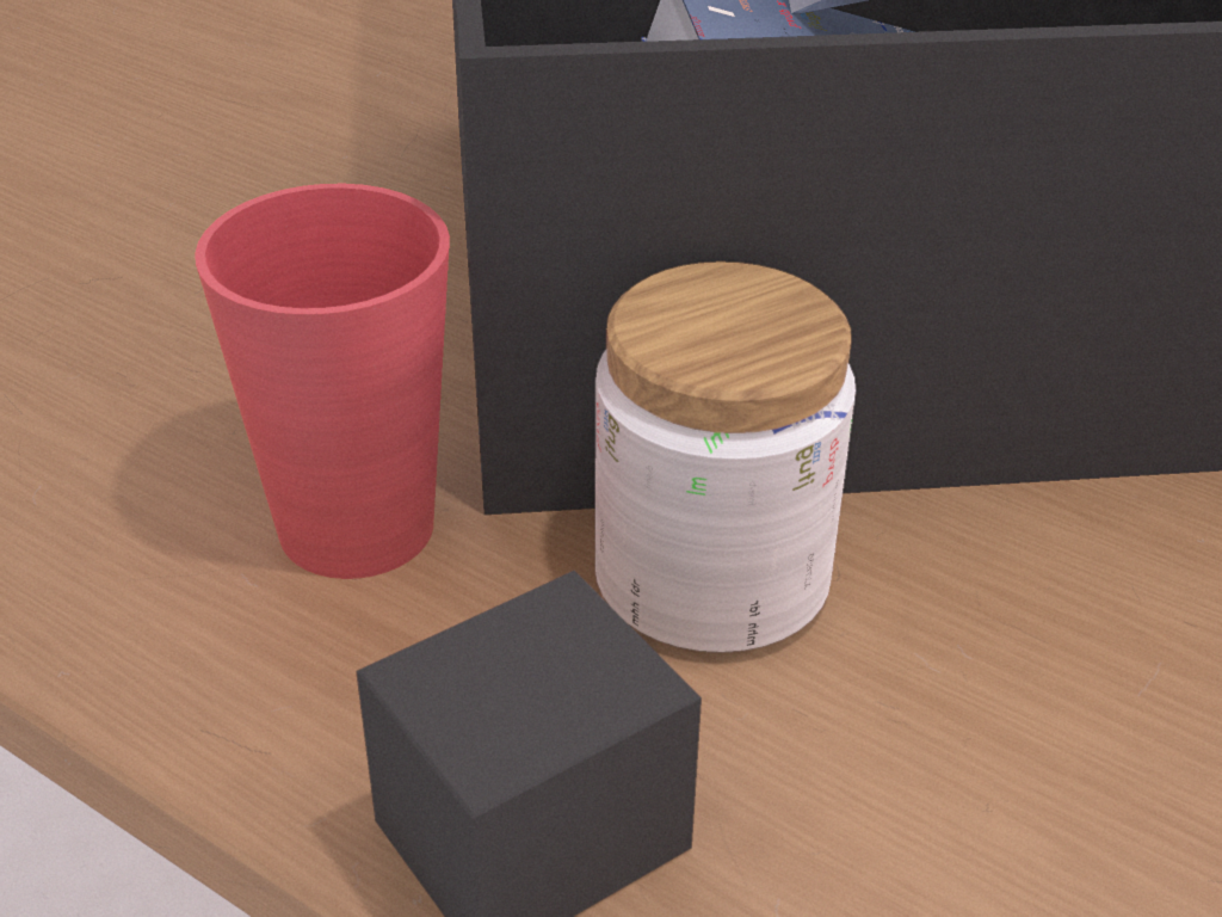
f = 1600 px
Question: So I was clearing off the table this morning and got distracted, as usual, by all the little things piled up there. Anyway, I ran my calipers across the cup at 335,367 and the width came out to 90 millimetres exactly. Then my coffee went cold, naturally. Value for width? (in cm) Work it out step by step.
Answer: Real span ≈ 9.0 cm (from the question)
There's nothing to calculate: the width is 9.0 cm.
